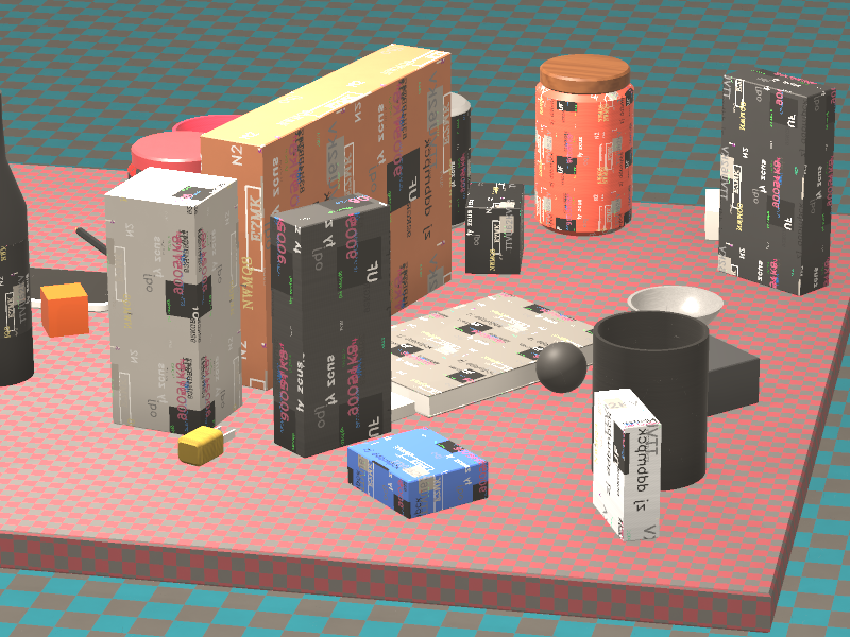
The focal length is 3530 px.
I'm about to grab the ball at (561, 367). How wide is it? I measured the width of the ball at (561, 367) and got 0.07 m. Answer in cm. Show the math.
Real size = 7.0 cm (from the question)
So the width is 7.0 cm.
